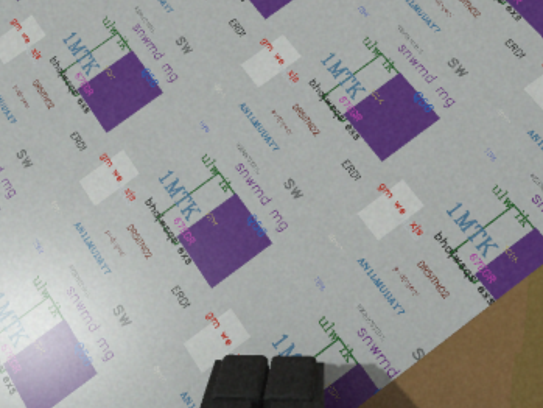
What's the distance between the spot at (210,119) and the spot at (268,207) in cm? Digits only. 3.4
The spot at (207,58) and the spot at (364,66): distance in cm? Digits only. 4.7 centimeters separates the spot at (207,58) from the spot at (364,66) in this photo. 4.7
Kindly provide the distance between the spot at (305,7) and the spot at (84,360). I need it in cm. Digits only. 11.8
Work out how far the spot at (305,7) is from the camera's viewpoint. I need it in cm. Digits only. 18
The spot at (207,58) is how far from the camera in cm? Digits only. 18.3
